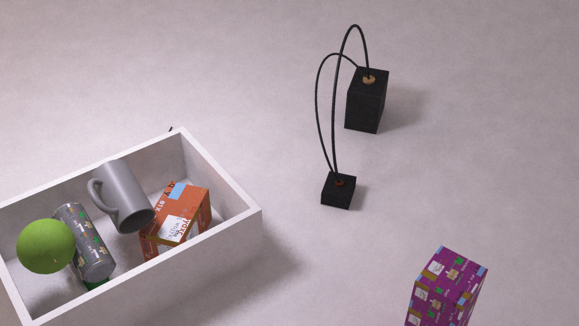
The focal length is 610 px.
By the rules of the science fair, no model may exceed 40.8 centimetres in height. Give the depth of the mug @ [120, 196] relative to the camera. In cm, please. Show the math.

Real span: about 12.2 cm
Endpoints: (100, 165), (138, 230)
Span in pixels = sqrt((138 - 100)^2 + (230 - 165)^2) = 75 px
Distance = focal length * real span / span in pixels = 610 * 12.2 / 75 = 99.2 cm
